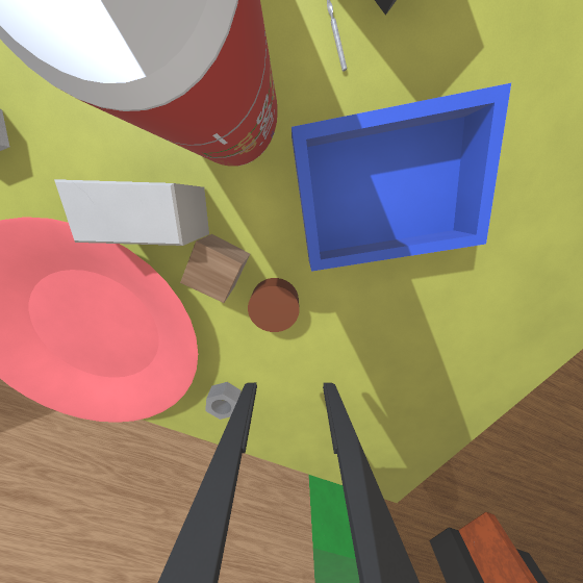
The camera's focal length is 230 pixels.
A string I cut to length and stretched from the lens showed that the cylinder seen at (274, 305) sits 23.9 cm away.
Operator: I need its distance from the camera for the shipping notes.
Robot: The camera is 23.9 cm from the cylinder seen at (274, 305).
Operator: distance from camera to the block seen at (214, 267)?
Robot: Depth: 20.5 cm.
